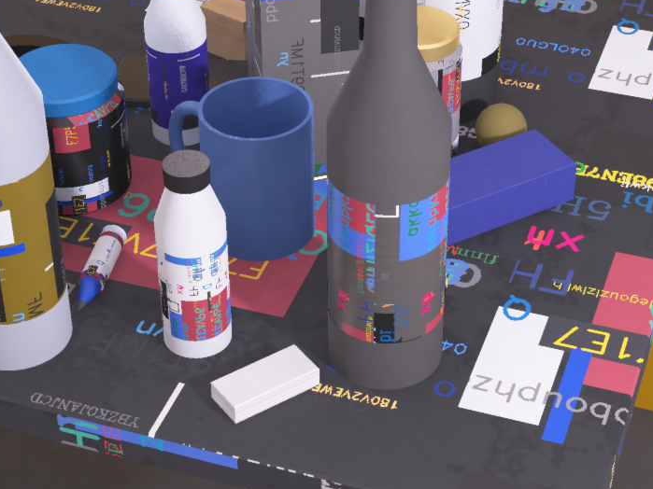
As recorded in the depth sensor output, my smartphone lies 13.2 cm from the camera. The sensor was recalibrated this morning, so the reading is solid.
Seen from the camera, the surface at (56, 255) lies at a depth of 109.7 cm.
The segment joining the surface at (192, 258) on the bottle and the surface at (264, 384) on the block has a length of 9.3 cm.
